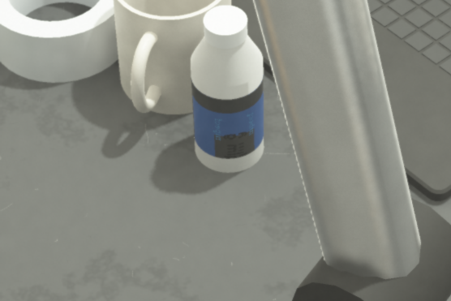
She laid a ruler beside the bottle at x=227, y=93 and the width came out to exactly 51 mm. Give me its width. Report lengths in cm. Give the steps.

Physical size ~ 5.1 cm (as stated)
So the width is 5.1 cm.
